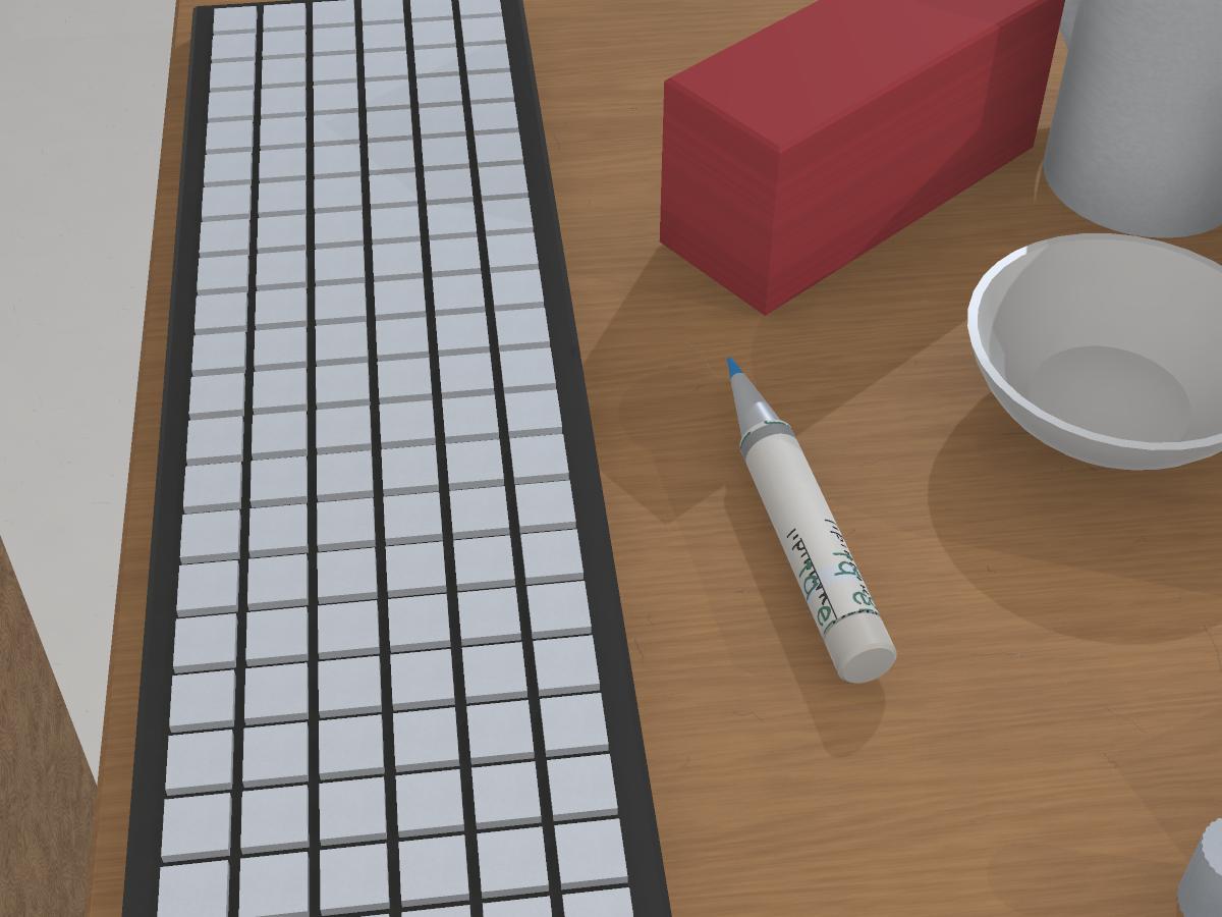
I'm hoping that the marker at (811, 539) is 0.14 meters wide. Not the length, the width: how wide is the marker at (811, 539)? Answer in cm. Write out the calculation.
Distance from the camera ≈ 49.6 cm
Edge pixels: (775, 530), (827, 506)
Size in the image = √((827 − 775)² + (530 − 506)²) = 57 px
Focal length ≈ 1730 px
True size = distance from the camera × size in the image ÷ focal length = 49.6 × 57 ÷ 1730 = 1.6 cm
